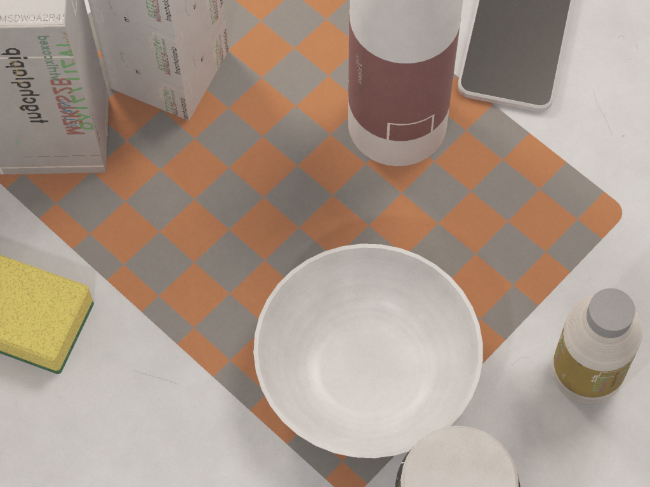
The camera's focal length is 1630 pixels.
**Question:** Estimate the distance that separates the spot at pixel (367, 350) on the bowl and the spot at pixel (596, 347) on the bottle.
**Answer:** 17.5 cm

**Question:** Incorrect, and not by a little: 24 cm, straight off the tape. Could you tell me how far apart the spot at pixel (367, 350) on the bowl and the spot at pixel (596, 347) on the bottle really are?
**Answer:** 24 cm

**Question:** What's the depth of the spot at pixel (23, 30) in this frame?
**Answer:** 143.9 cm

